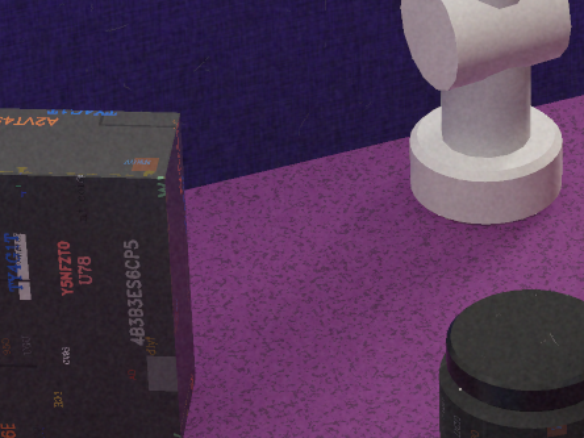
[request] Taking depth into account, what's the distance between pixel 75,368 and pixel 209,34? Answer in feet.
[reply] about 1.5 ft
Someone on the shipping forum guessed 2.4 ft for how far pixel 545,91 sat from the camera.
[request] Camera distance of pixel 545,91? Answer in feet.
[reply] about 7.3 ft
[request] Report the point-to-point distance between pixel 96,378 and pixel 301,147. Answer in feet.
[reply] about 1.6 ft
